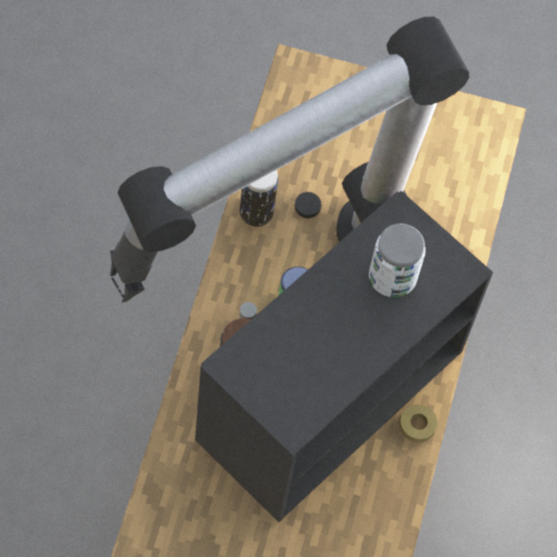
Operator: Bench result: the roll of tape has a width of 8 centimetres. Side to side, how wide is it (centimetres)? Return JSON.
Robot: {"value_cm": 8}
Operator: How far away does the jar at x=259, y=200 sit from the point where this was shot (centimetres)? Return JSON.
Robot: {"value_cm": 427}
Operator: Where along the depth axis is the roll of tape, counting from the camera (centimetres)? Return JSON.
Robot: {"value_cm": 418}
